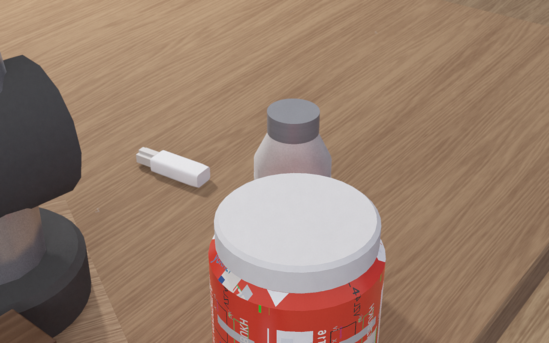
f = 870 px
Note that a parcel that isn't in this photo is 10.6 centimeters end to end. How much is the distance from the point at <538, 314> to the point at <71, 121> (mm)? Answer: 1363mm.
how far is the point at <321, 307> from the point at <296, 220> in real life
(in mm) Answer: 42mm.
